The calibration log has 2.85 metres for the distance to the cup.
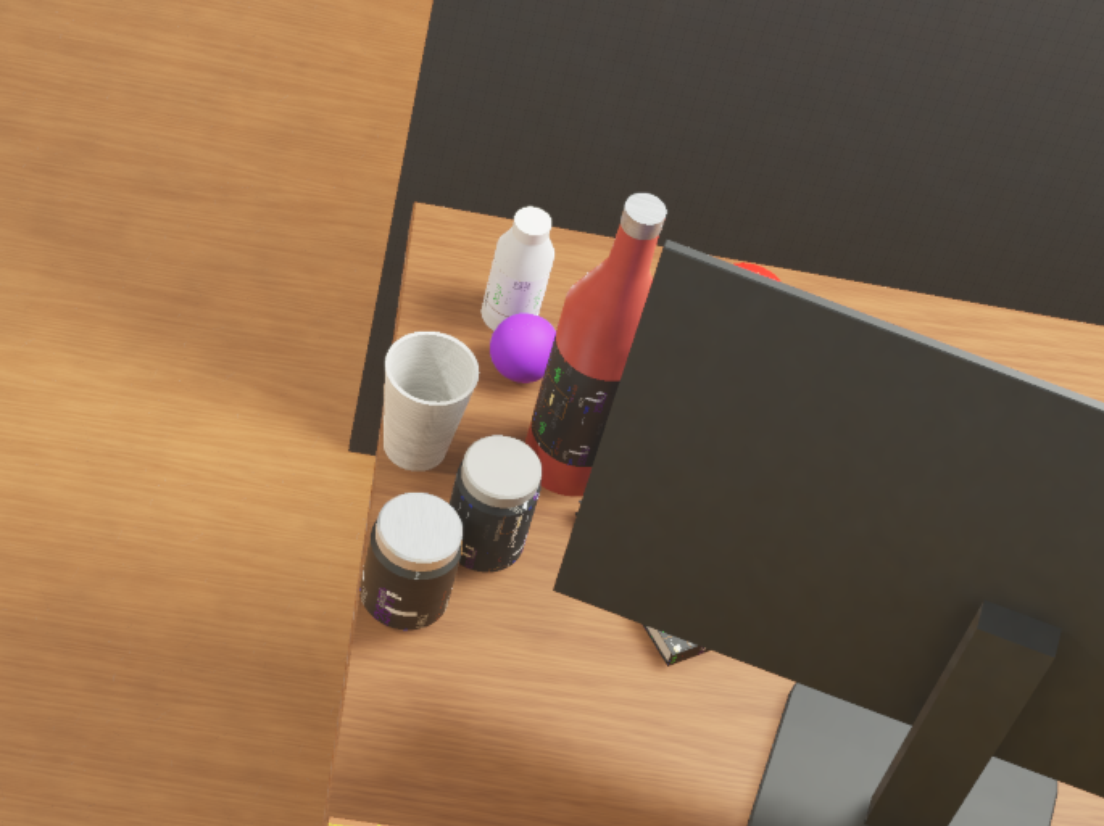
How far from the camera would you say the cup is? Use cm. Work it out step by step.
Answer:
Distance ≈ 285.0 cm (from the question)
Answer: 285.0 cm
